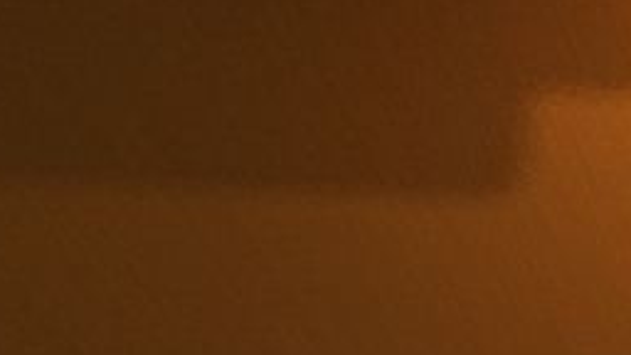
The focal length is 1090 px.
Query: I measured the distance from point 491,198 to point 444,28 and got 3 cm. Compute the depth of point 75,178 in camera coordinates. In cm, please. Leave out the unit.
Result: 17
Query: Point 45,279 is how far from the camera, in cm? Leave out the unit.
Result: 18.3
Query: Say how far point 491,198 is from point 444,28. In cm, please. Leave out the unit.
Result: 3
